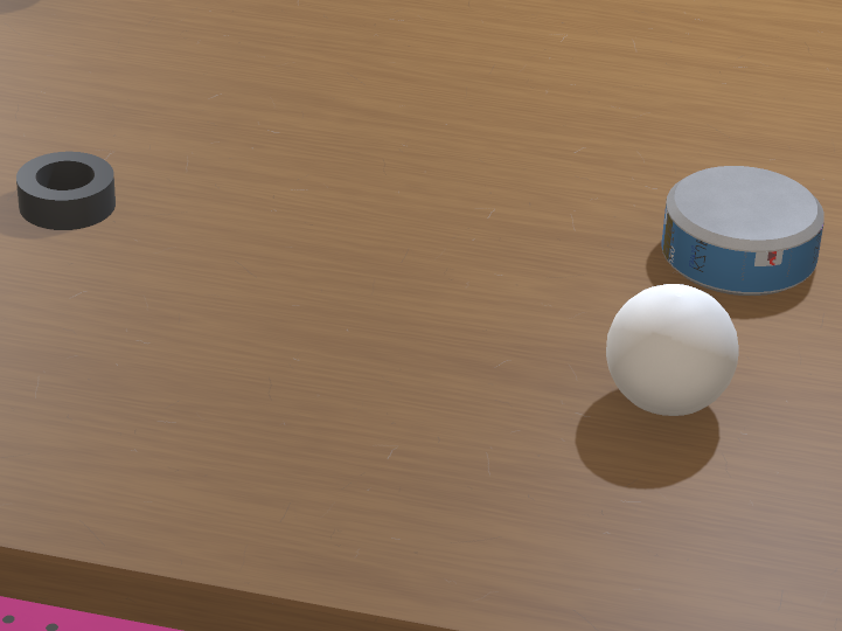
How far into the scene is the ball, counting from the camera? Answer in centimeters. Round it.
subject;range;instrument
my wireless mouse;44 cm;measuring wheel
Around 98 cm
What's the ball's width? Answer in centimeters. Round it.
Around 6 cm
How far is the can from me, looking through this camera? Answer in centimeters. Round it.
Around 110 cm
